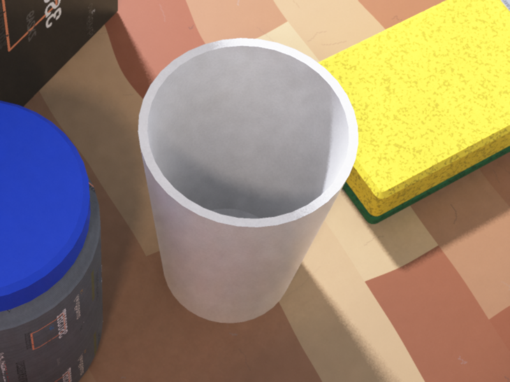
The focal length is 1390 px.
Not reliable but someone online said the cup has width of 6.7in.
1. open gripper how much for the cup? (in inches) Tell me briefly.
2.8in wide.
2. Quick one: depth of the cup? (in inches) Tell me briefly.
That's 20.7in.
